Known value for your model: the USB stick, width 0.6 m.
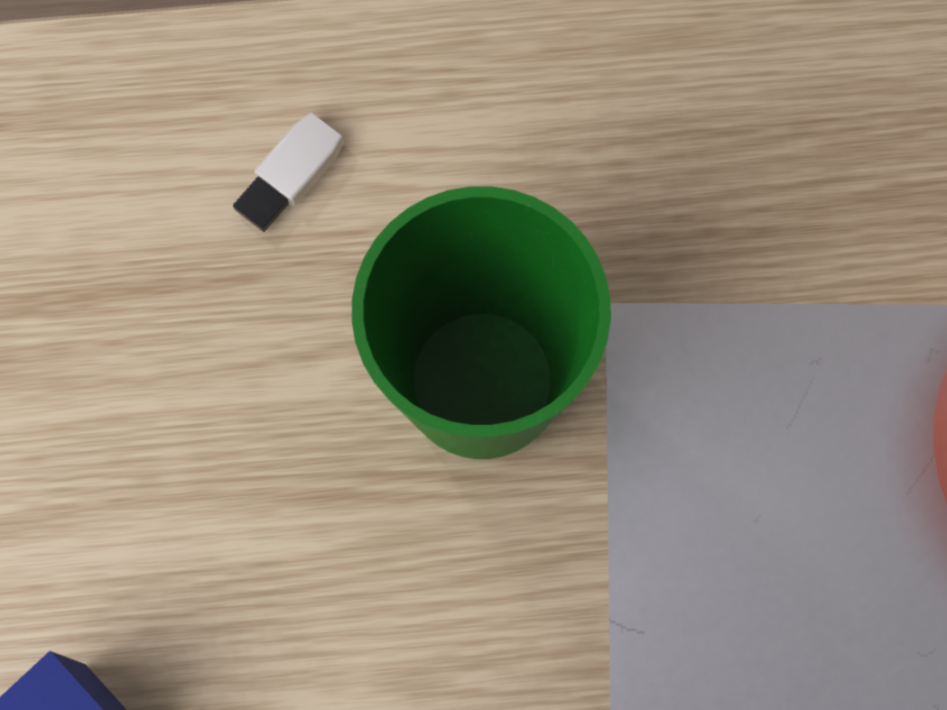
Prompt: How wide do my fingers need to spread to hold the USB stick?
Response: It looks closer to 0.6 inches, so I'd double-check that 0.6 m.

